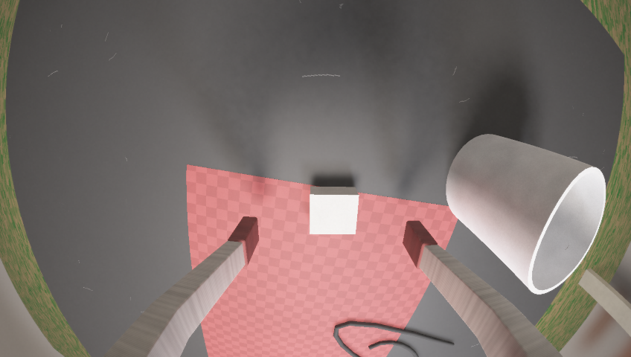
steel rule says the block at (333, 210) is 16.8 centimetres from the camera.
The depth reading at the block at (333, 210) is 16.8 centimetres.
